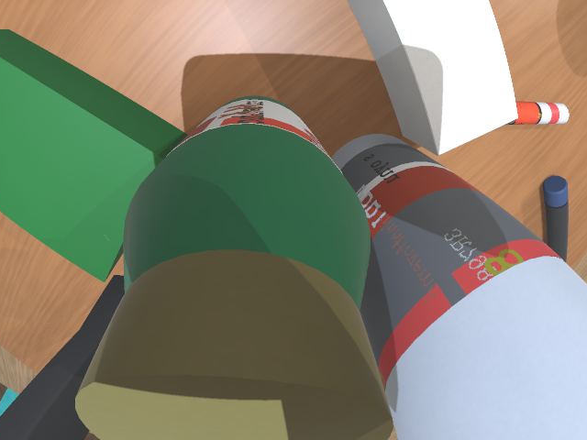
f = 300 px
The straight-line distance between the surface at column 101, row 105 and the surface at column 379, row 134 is 0.099 meters.
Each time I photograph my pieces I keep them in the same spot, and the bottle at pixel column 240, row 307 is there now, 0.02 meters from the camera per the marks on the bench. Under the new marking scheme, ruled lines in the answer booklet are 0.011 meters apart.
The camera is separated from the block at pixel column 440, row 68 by 0.074 meters.
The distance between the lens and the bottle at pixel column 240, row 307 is 0.02 meters.
